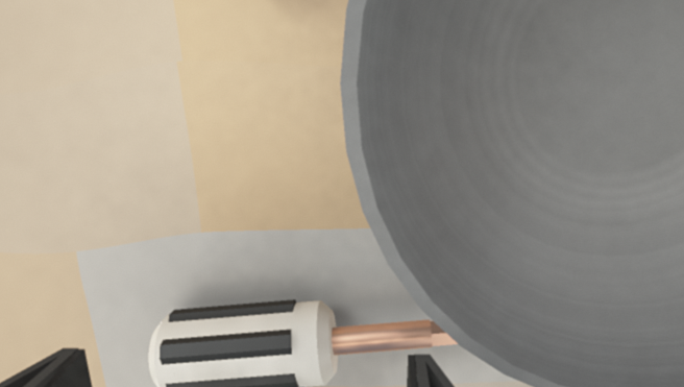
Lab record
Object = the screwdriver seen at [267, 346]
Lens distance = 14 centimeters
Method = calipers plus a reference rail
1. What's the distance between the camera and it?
According to the information above, 14 centimeters.
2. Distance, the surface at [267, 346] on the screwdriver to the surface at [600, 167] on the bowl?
It comes to 10 centimeters.
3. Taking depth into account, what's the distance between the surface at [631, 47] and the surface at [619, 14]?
Straight line: 0.9 centimeters.
